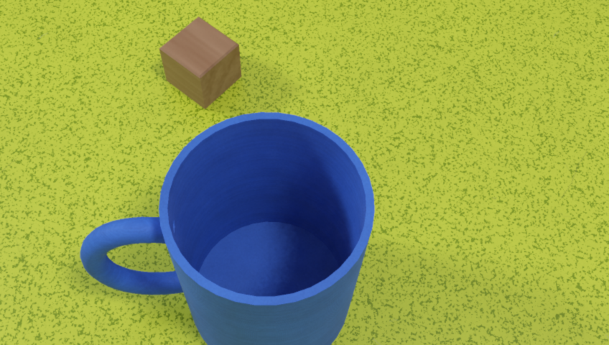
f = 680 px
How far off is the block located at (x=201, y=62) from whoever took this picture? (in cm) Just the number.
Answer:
35.4
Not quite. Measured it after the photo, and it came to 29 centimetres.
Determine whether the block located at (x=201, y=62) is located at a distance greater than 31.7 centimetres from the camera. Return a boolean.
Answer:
false
